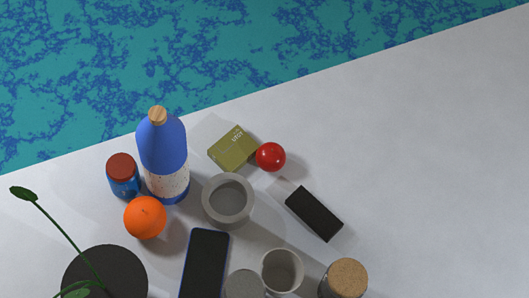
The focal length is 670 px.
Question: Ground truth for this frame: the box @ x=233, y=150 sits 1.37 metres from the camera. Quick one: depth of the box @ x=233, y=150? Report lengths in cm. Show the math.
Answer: Depth ≈ 137.0 cm (as stated)
Answer: 137.0 cm
